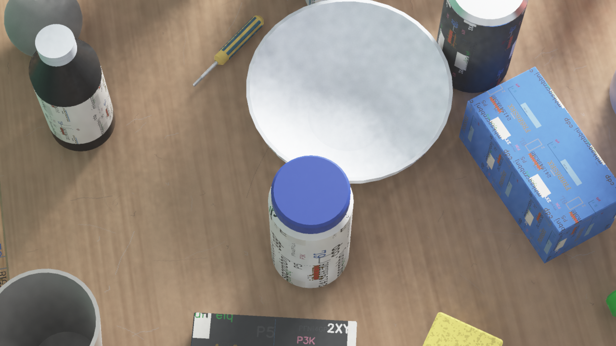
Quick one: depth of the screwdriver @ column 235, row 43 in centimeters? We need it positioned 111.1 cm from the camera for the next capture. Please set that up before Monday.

114.8

